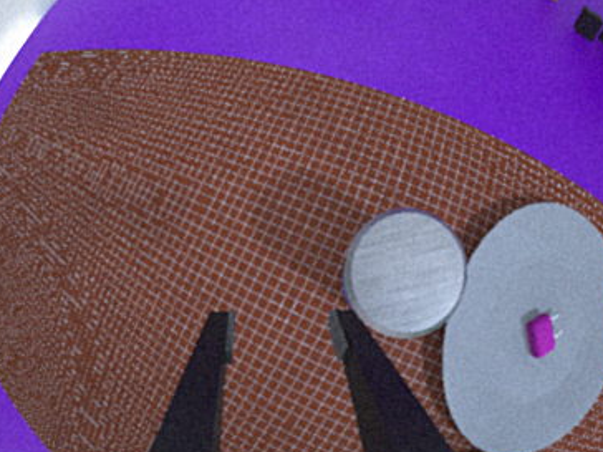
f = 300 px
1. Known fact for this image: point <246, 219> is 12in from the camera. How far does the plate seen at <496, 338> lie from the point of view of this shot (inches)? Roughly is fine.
10in
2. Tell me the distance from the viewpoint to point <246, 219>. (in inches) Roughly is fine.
12in
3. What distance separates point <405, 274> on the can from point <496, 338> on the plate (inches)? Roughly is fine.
7in
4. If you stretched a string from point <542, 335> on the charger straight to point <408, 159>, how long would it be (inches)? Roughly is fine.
9in
